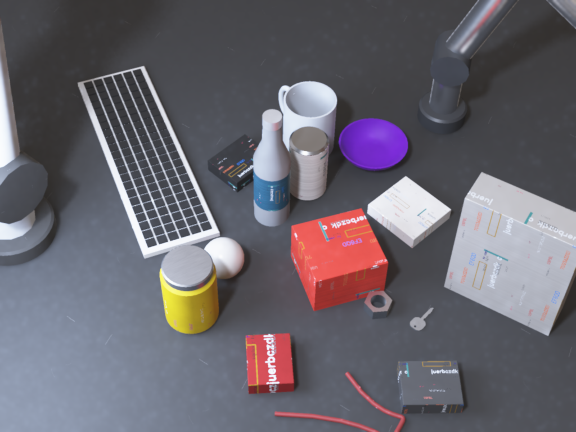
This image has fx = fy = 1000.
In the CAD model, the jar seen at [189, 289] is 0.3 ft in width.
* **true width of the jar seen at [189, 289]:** 0.3 ft
